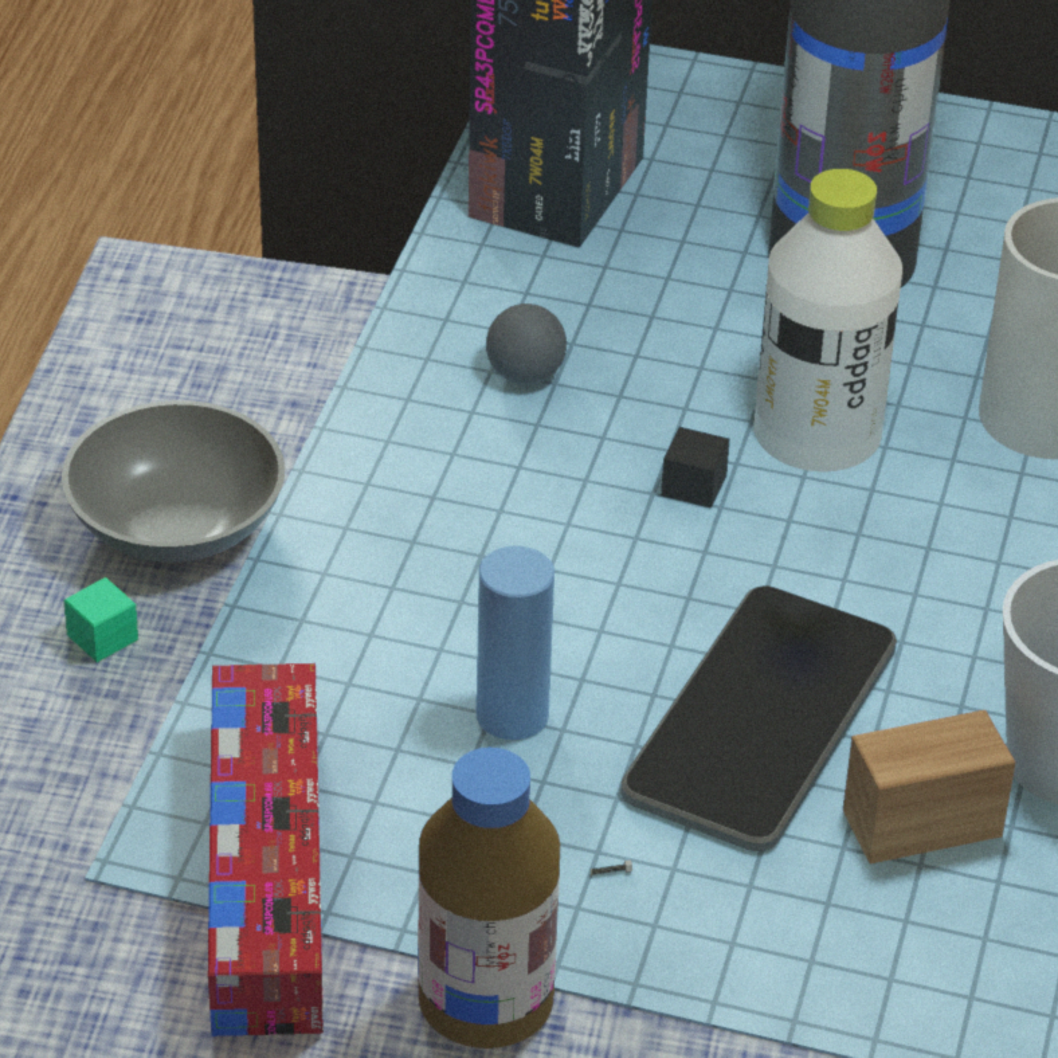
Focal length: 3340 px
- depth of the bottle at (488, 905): 128cm
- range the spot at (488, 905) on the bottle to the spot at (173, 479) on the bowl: 38cm
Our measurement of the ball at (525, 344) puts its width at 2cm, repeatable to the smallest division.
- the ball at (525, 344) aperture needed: 2cm
